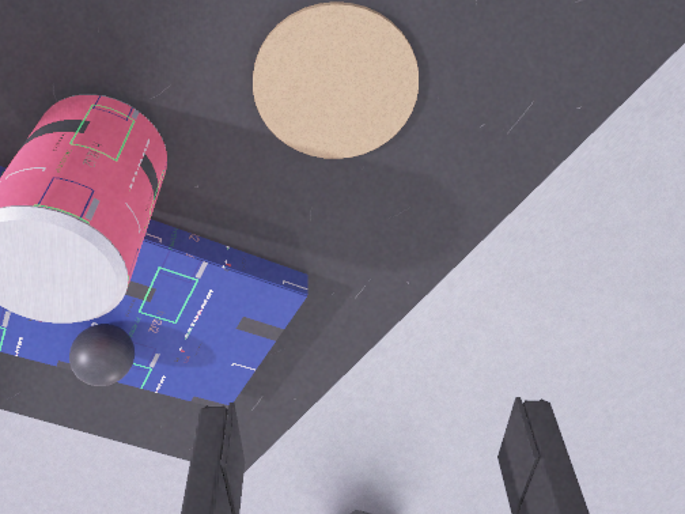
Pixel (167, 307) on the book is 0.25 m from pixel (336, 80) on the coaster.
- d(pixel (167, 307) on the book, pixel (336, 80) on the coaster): 0.25 m
